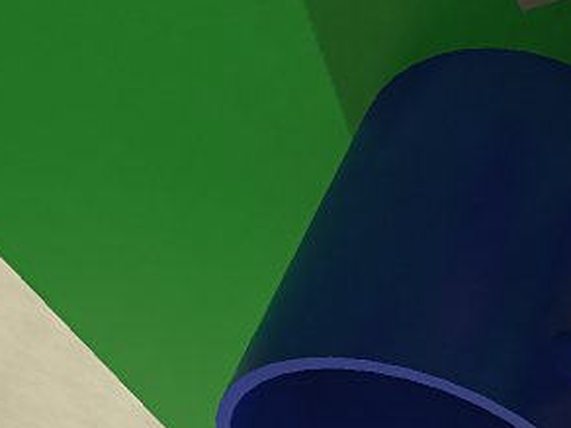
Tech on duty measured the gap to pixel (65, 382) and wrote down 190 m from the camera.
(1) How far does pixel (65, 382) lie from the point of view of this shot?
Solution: About 1.847 m, going by the photo. Is 190 m a typo?
